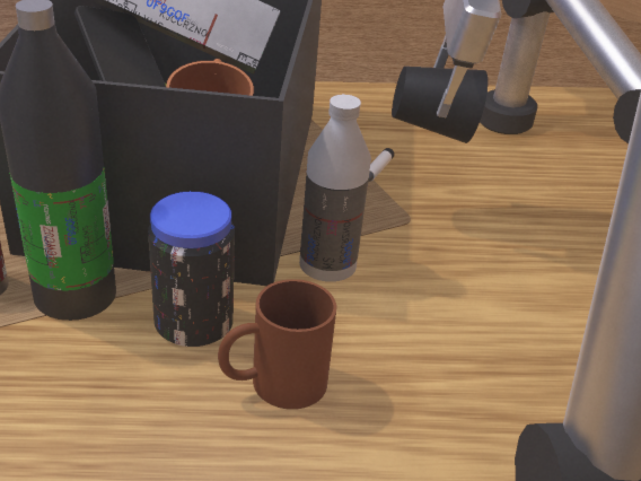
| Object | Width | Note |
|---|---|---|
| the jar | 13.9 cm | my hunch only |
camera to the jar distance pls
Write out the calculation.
Physical size ≈ 7.7 cm
Edges: (150, 269), (233, 269)
Size in pixels = 233 - 150 = 83 px
Focal length ≈ 850 px
Distance = focal length * physical size / size in pixels = 850 * 7.7 / 83 = 78.9 cm
